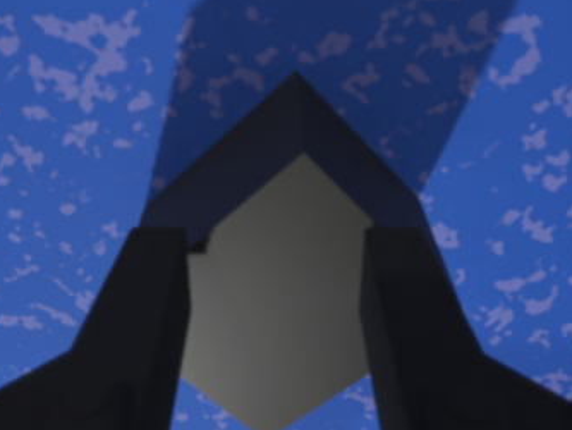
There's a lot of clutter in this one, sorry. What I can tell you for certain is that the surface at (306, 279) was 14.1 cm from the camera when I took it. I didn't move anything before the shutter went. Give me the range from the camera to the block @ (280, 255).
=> 13.8 cm
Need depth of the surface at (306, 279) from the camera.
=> 14.1 cm
